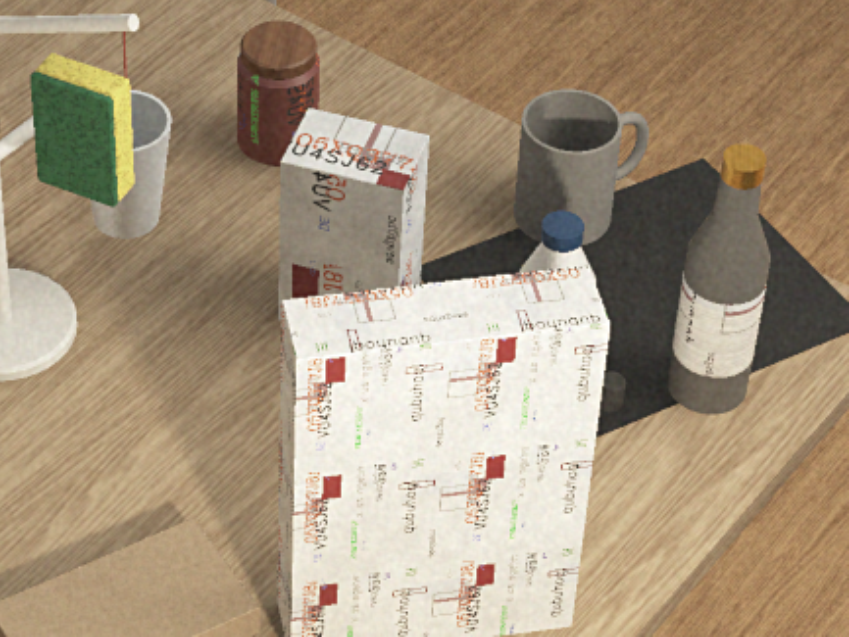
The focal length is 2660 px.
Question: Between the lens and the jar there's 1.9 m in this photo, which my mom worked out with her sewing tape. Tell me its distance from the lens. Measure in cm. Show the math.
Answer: Depth ≈ 190.0 cm, as given
No estimate is needed, so the answer is 190.0 cm.
